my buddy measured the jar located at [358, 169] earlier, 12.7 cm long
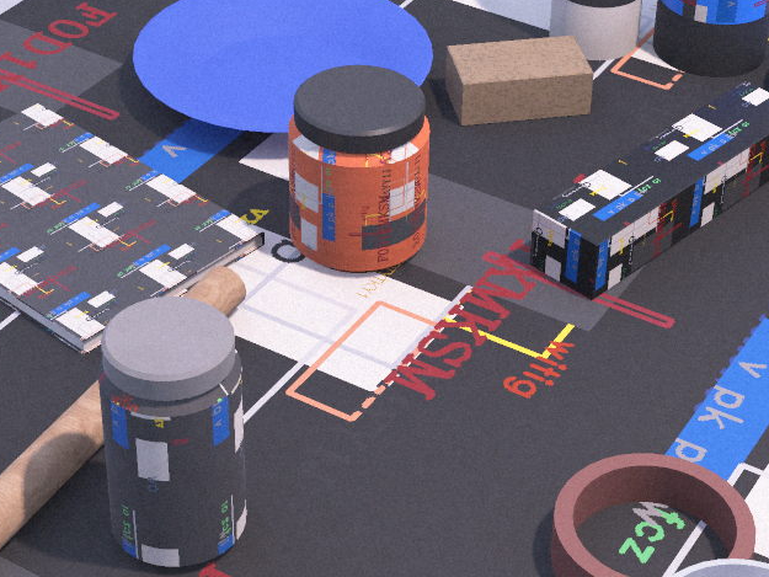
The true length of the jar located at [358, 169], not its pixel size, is 12.7 cm.
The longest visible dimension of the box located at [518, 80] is 10.3 cm.
